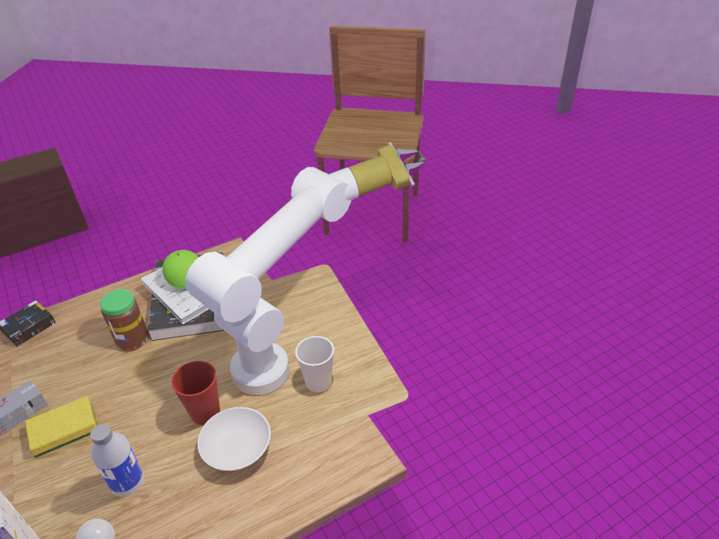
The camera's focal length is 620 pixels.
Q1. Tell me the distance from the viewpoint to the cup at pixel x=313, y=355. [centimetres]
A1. 118.6 cm

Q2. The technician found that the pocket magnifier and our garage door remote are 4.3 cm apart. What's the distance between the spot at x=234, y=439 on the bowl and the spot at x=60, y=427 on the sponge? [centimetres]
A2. 31.3 cm

